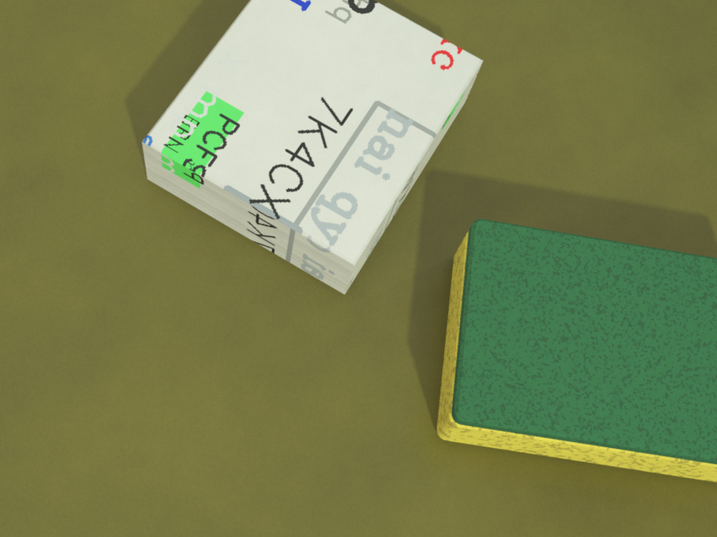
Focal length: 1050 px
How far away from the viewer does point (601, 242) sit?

Roughly 31.7 cm.

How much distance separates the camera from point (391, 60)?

Somewhere near 33.2 cm.

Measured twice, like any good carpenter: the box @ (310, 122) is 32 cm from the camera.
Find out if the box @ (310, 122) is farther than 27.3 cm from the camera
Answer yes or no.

Yes.

